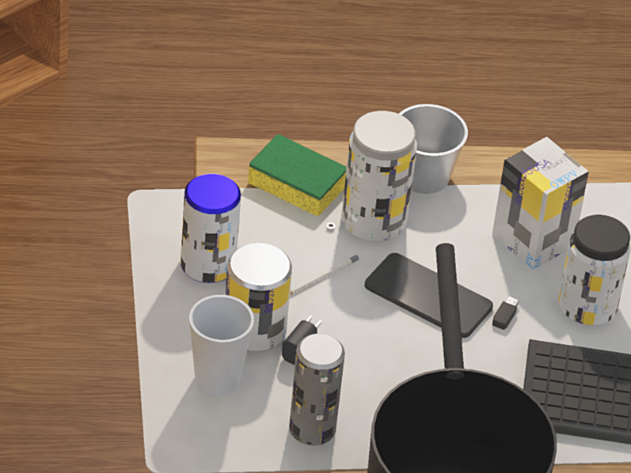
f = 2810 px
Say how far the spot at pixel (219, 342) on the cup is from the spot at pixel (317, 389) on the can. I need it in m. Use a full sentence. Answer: The segment joining the spot at pixel (219, 342) on the cup and the spot at pixel (317, 389) on the can has a length of 0.12 m.
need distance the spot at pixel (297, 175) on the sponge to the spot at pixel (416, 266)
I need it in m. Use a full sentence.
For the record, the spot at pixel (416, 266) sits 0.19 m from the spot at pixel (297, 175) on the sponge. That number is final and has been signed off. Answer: In the real scene, the spot at pixel (297, 175) on the sponge and the spot at pixel (416, 266) are separated by 0.19 m, point to point.
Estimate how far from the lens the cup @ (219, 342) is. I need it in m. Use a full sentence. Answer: The range from the camera to the cup @ (219, 342) is 3.12 m.
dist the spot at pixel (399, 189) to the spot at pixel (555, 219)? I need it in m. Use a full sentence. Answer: A string stretched from the spot at pixel (399, 189) to the spot at pixel (555, 219) would measure 0.19 m.
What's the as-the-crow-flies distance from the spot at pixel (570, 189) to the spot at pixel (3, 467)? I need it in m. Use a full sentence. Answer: The direct distance between the spot at pixel (570, 189) and the spot at pixel (3, 467) works out to 1 m.
